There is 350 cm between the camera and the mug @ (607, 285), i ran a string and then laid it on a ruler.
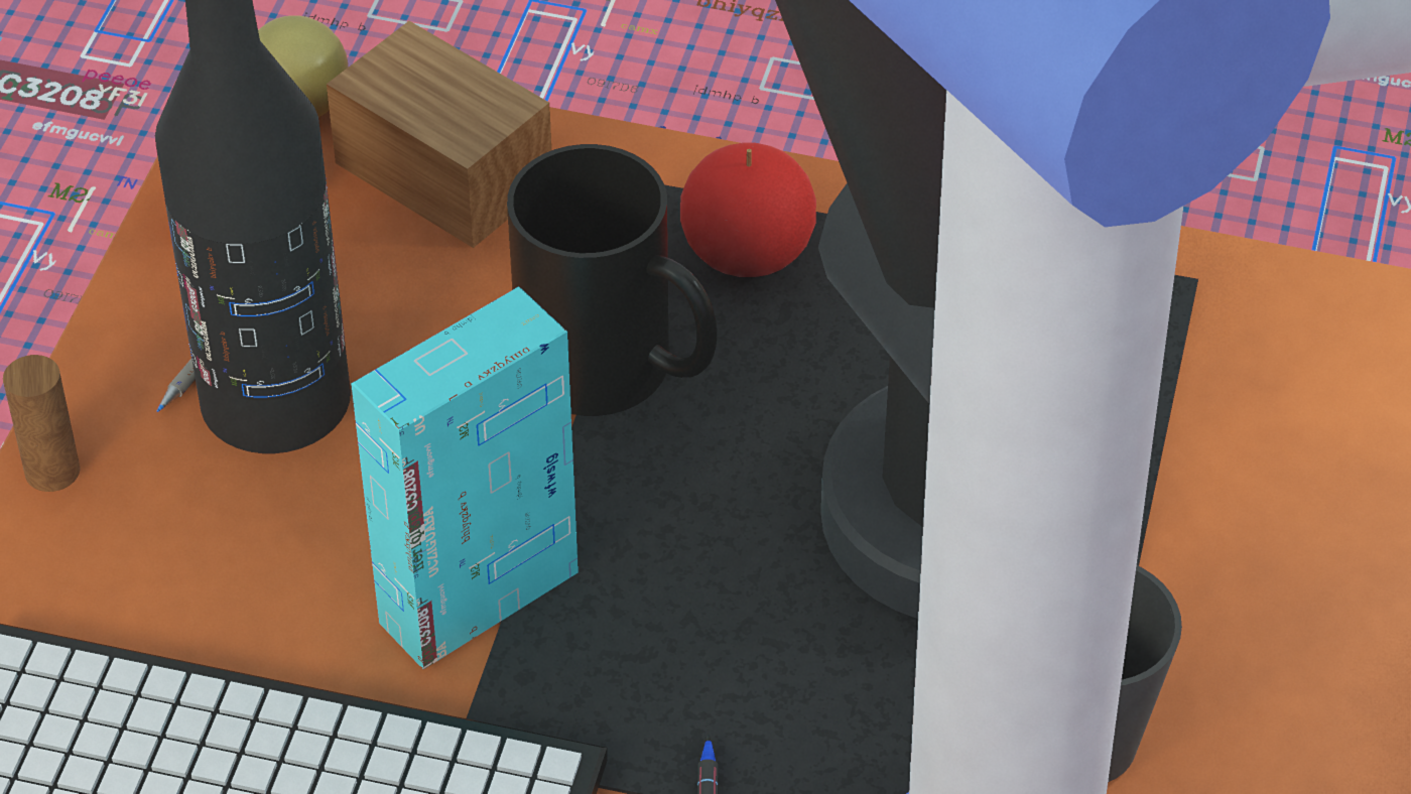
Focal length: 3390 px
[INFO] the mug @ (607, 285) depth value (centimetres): 350
